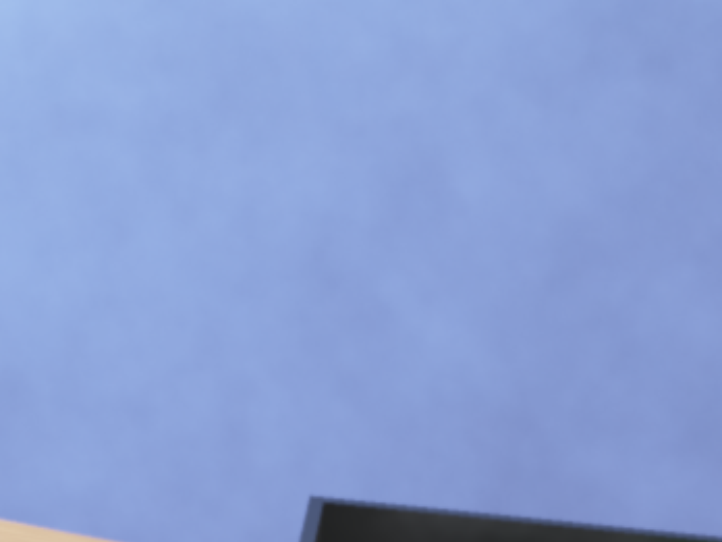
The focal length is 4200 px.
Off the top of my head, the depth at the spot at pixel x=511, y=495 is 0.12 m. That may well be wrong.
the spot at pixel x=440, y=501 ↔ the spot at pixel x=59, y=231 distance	0.2 m
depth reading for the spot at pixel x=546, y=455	1.73 m
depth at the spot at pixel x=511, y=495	1.73 m
